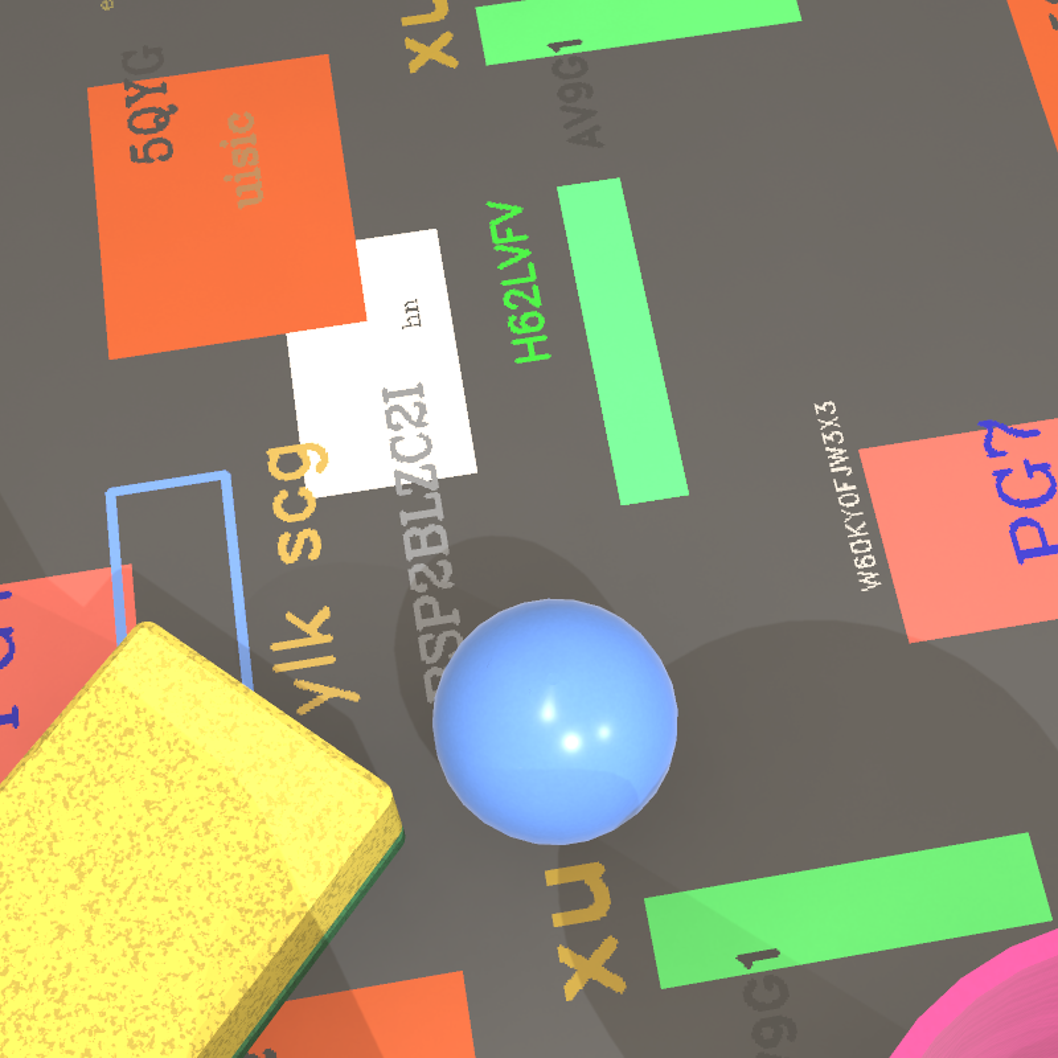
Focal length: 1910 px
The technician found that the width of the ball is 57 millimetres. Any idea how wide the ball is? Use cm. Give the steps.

True size ≈ 5.7 cm (given)
There's nothing to calculate: the width is 5.7 cm.
